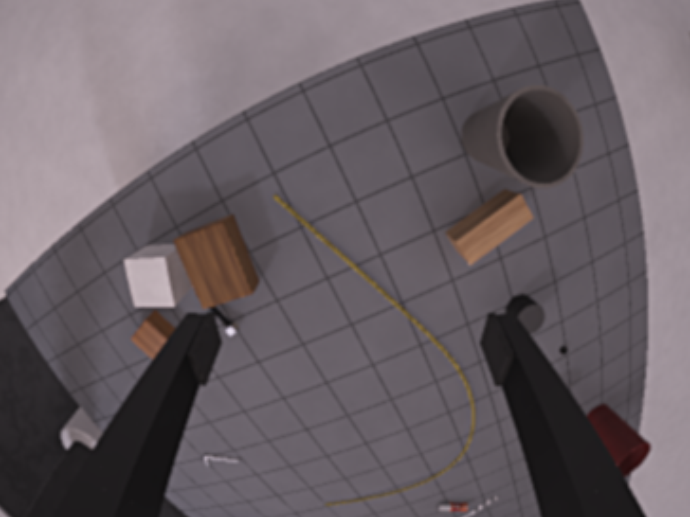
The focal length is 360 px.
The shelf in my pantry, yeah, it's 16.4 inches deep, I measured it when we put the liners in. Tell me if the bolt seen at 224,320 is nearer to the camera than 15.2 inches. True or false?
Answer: True
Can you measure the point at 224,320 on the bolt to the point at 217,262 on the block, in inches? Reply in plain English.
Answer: 2.8 inches or so.
